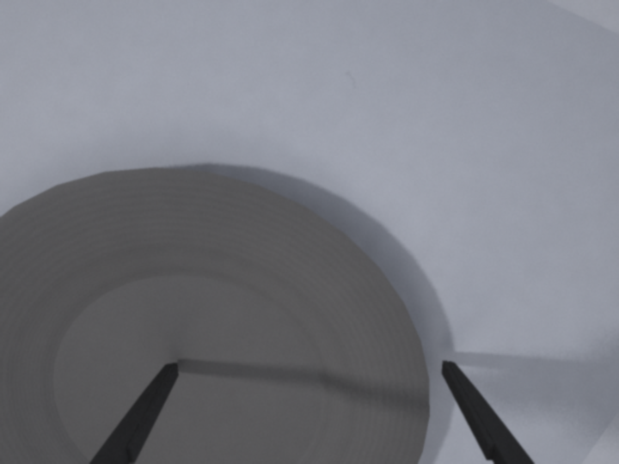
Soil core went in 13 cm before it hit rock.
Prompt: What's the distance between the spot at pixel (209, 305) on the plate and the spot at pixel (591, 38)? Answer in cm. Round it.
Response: Estimated: 16 cm.

